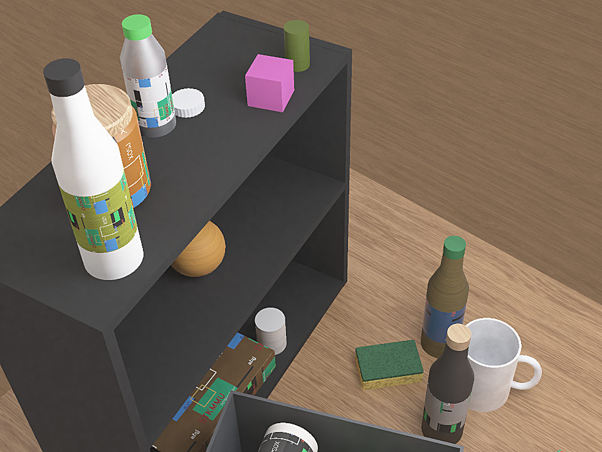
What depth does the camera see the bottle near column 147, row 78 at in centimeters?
93.3 centimeters.
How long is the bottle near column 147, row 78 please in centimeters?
14.4 centimeters.
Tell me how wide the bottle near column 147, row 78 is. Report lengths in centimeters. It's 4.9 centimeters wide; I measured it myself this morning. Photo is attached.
4.9 centimeters.
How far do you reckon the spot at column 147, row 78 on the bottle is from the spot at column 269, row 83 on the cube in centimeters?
14.6 centimeters.
